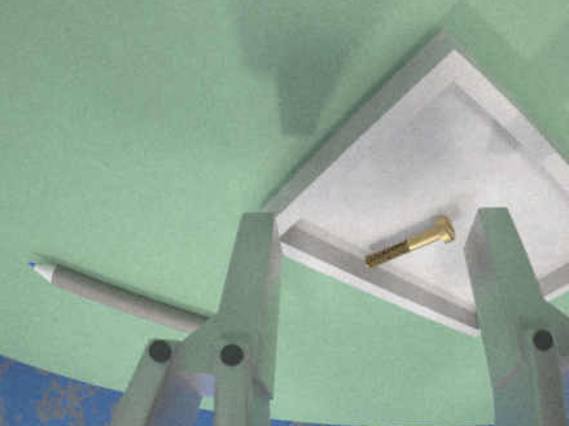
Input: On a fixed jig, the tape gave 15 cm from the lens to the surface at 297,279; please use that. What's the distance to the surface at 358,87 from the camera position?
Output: 8.9 cm
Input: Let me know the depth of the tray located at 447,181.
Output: 10.3 cm
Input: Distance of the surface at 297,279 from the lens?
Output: 15 cm
